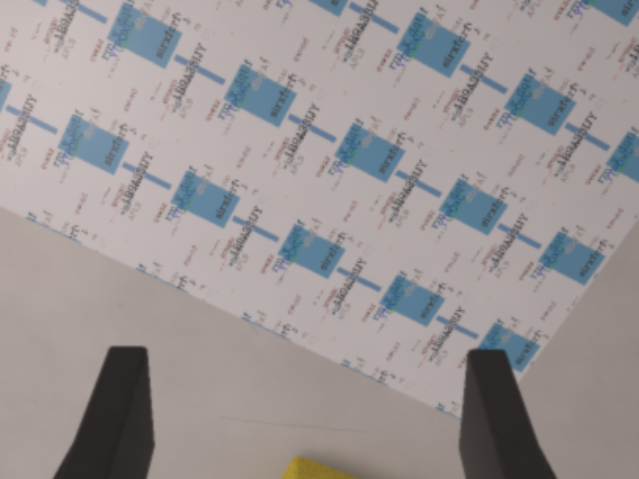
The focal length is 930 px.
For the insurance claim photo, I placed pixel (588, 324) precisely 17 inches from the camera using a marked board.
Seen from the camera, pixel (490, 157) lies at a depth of 15.7 inches.
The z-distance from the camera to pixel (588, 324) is 17 inches.
